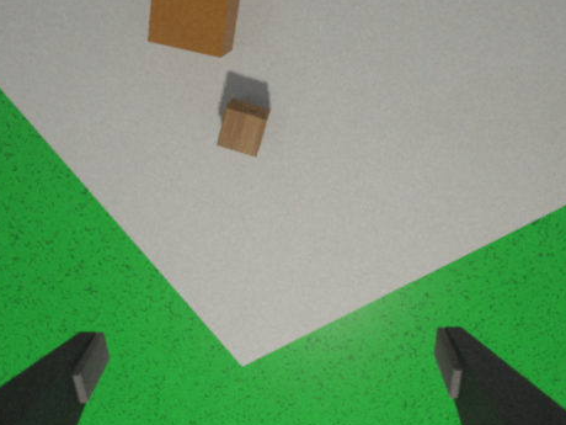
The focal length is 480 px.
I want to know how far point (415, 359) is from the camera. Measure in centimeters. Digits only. 42.3
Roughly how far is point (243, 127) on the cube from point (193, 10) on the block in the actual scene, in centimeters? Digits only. 7.7
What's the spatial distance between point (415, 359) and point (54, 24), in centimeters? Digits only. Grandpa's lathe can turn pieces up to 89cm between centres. 38.6
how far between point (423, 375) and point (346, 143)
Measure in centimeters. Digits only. 23
